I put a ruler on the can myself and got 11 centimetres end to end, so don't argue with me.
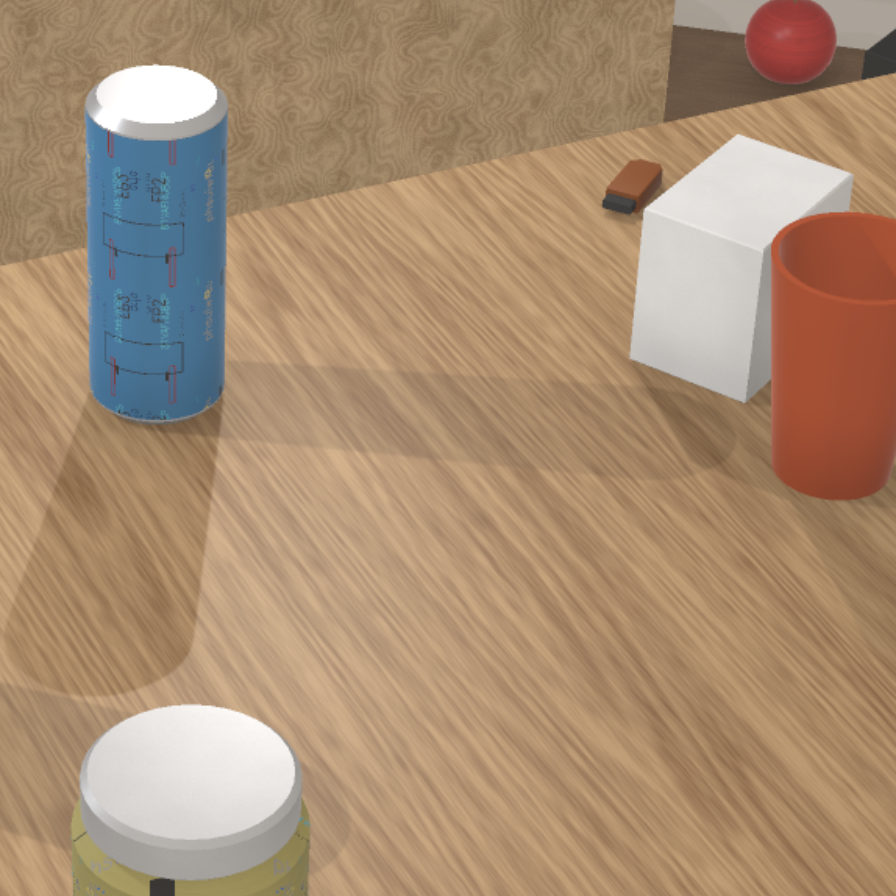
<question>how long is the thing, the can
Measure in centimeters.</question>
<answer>11 centimetres</answer>
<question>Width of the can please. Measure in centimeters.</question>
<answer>4 centimetres</answer>
